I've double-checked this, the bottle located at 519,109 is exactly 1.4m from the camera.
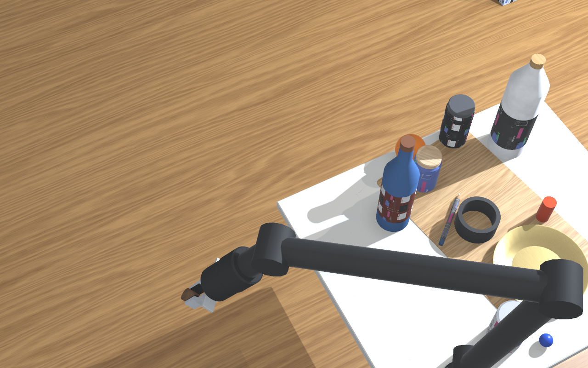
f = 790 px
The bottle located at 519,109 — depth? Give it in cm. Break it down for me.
Distance from the camera = 140.0 cm (from the question)
Answer: 140.0 cm
